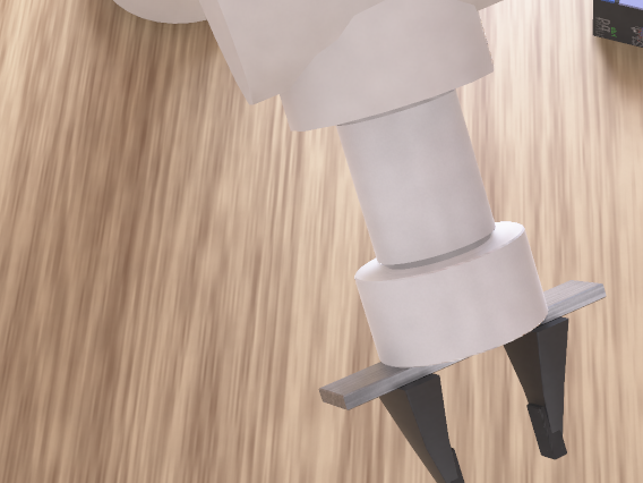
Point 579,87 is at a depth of 940 mm.
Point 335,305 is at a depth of 889 mm.
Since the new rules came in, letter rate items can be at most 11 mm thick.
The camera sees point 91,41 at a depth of 1017 mm.
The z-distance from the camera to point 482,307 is 546 mm.
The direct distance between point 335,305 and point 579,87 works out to 210 mm.
